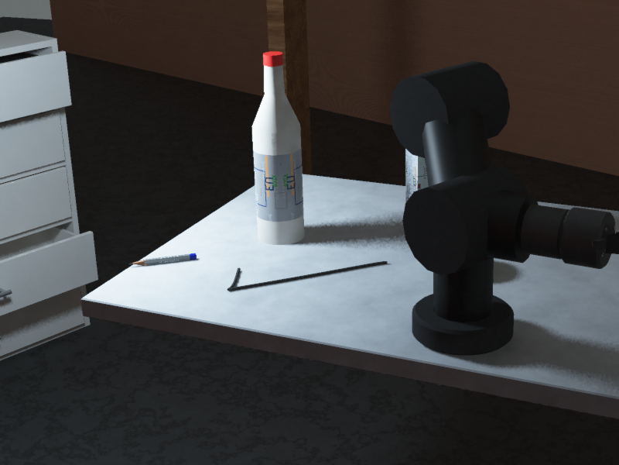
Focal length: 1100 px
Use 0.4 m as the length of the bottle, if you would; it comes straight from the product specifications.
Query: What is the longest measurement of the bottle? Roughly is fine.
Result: 0.4 m
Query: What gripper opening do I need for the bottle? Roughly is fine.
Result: 0.1 m
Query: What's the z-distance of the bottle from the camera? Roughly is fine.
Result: 2.2 m
